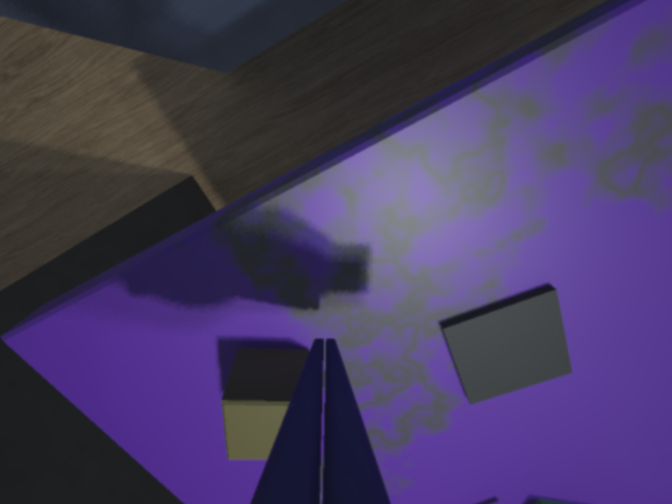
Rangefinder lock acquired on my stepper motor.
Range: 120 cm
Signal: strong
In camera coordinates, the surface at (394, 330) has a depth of 15.7 cm.
